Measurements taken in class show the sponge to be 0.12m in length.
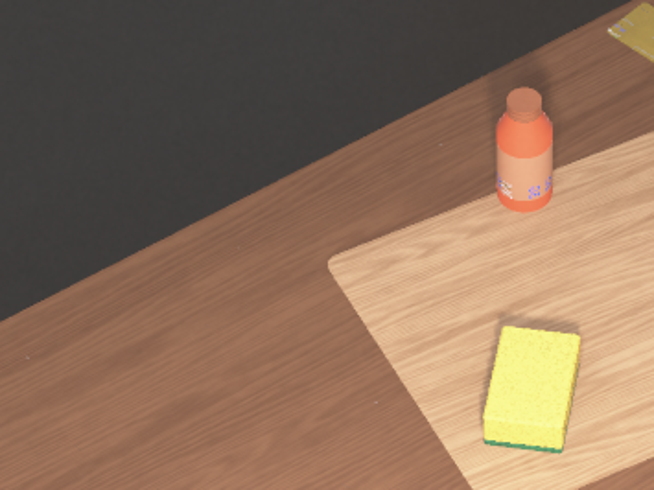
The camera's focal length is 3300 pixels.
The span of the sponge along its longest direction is 0.12m.
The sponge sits 3.05m from the camera.
